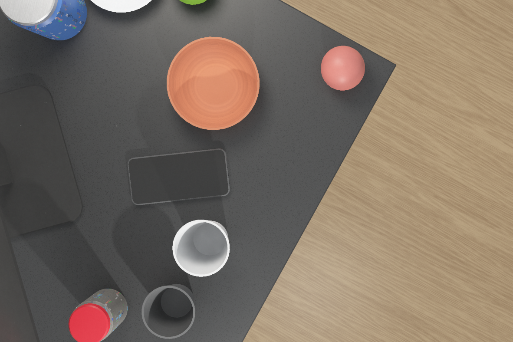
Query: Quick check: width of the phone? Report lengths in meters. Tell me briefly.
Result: About 0.073 meters.
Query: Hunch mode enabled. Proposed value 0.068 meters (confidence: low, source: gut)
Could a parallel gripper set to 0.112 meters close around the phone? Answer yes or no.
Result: yes
